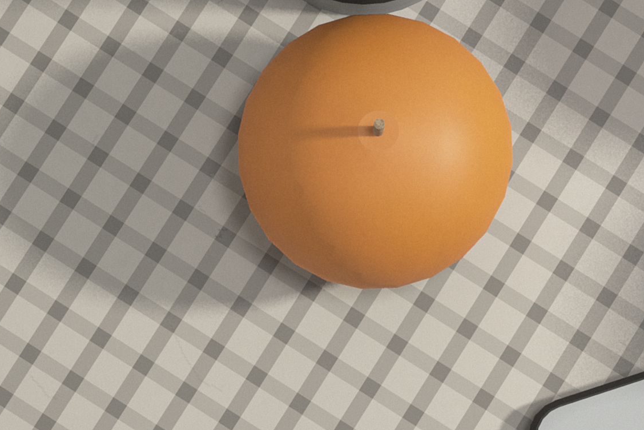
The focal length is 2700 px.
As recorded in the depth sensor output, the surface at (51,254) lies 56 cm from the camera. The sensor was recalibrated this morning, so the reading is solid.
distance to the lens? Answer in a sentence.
That's 56 cm.

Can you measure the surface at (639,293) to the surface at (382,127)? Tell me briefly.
Straight line: 8.4 cm.

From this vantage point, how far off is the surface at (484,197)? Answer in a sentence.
The camera is 52.4 cm from the surface at (484,197).

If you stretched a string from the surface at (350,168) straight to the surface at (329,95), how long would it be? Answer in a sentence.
It comes to 1.5 cm.

